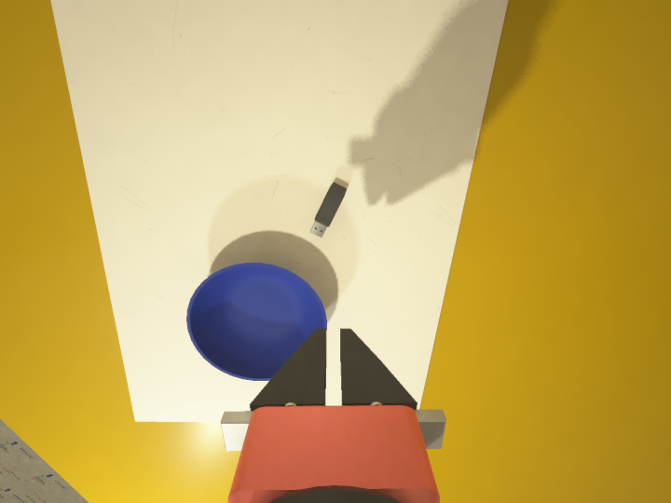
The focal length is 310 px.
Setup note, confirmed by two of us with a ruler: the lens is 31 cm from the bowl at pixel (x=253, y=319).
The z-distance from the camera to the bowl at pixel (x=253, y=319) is 31 cm.
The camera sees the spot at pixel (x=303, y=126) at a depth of 25 cm.
